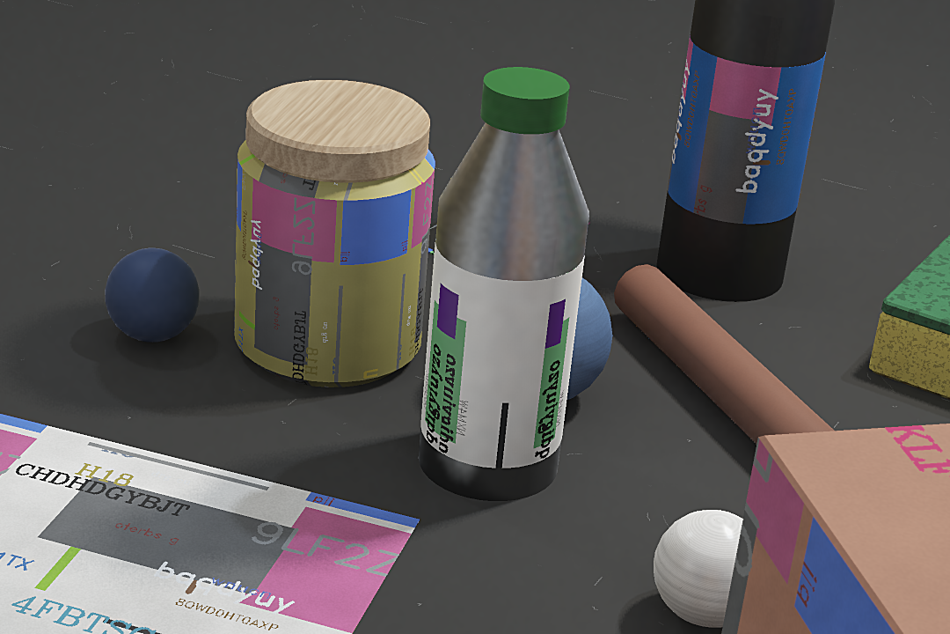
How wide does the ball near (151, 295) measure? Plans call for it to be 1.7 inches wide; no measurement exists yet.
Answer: 1.5 inches
